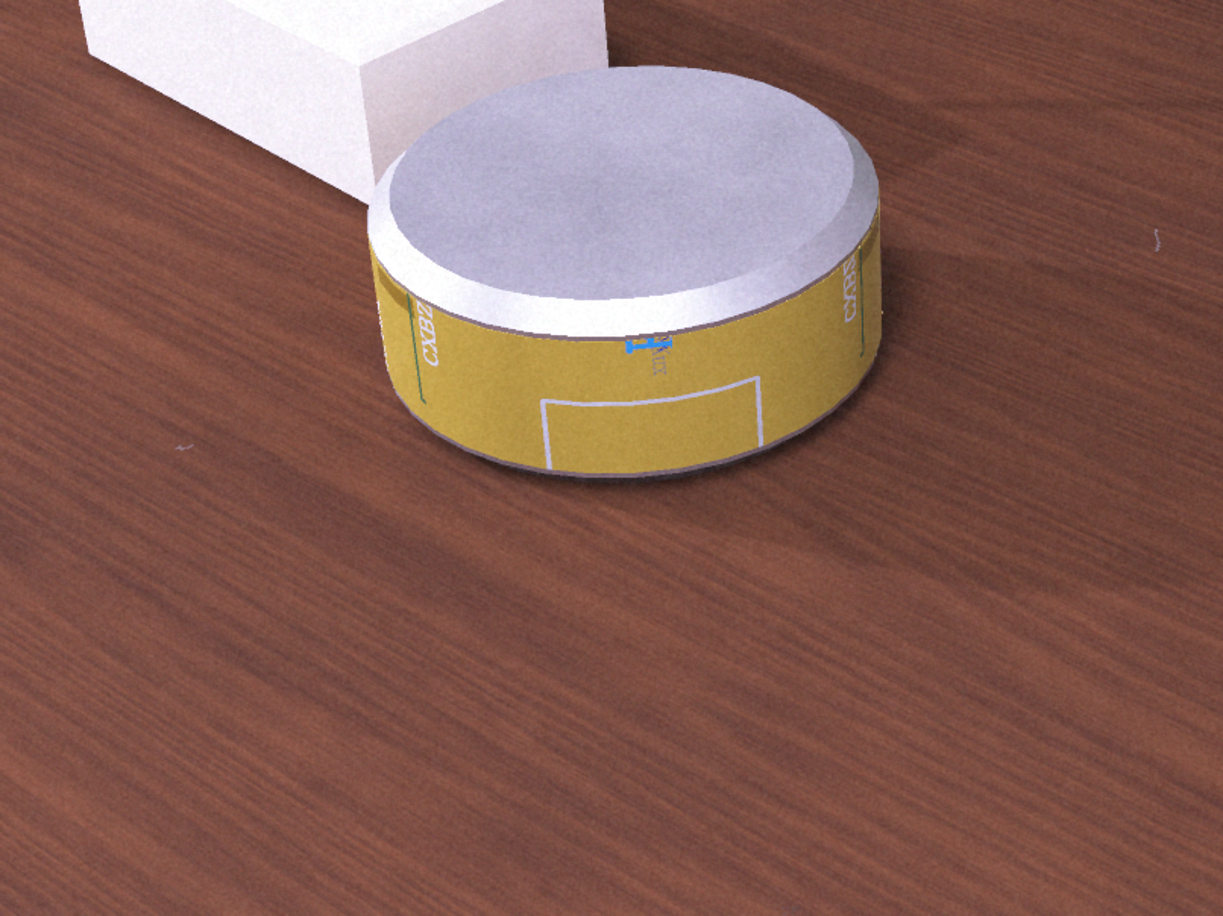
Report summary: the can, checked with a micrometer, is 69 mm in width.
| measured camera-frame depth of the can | 369 mm. |
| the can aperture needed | 69 mm. |
